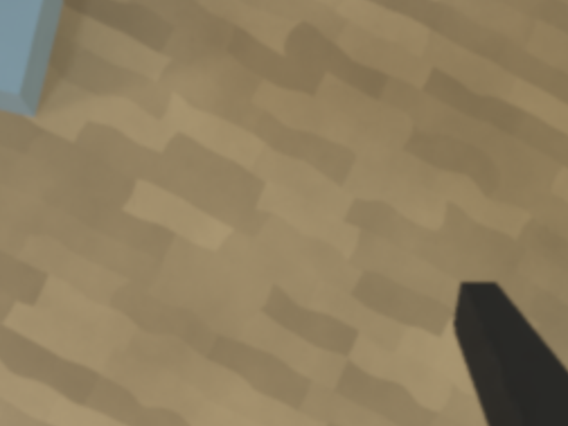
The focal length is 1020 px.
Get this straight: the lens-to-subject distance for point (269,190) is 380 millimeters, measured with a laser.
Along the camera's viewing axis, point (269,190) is 380 millimeters out.
